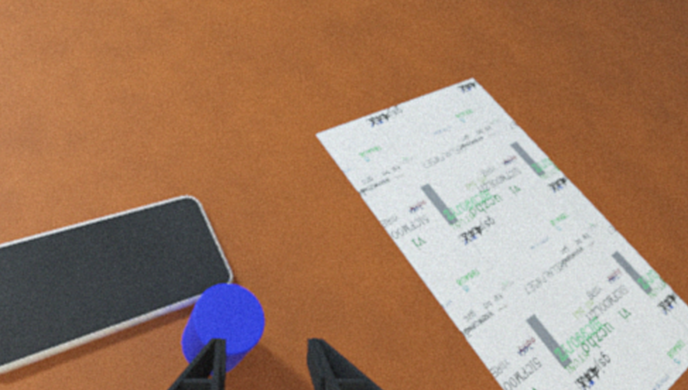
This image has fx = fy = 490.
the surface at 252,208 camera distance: 349mm
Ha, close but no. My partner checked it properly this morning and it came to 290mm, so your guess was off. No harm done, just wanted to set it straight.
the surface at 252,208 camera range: 290mm
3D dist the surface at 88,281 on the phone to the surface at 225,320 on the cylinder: 77mm
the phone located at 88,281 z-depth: 220mm
